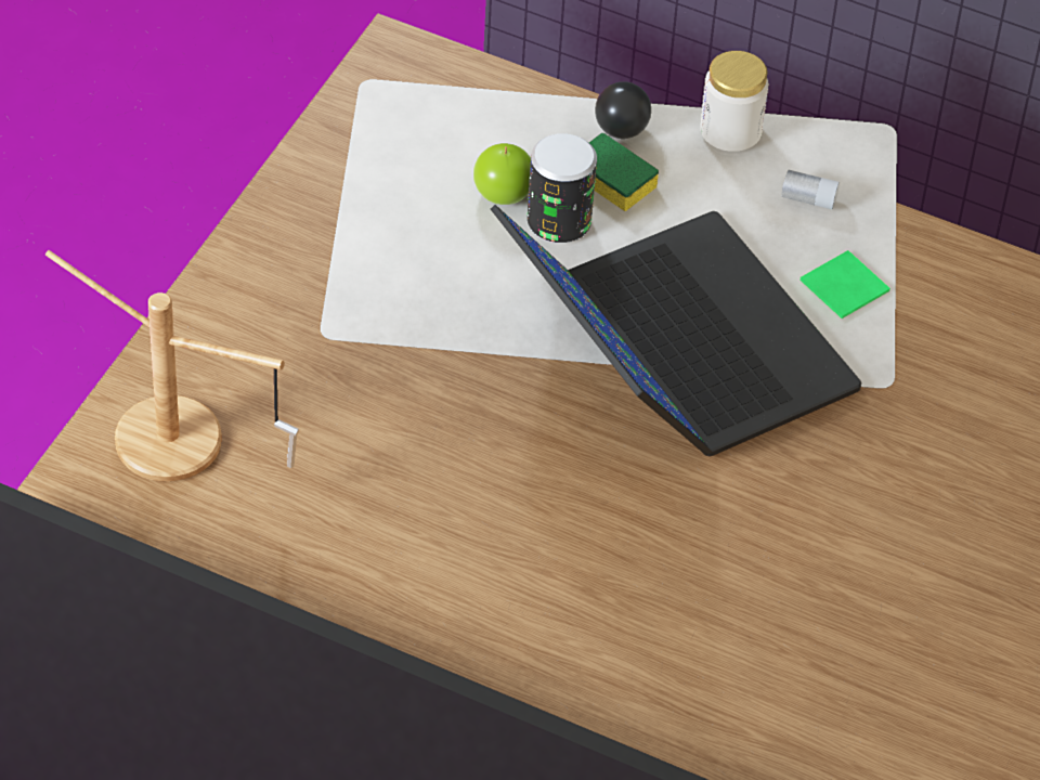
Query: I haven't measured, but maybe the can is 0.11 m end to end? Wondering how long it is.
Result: 0.13 m.
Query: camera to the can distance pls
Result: 3.67 m.
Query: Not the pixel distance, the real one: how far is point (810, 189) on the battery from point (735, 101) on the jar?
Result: 0.13 m.
